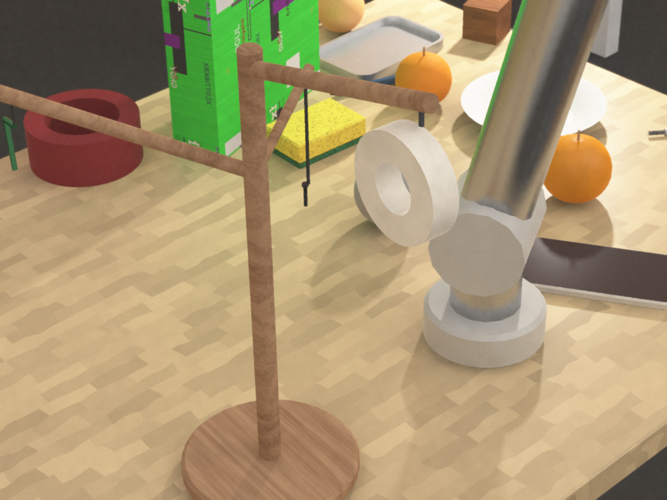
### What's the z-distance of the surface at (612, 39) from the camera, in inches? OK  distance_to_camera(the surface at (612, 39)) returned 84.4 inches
84.4 inches

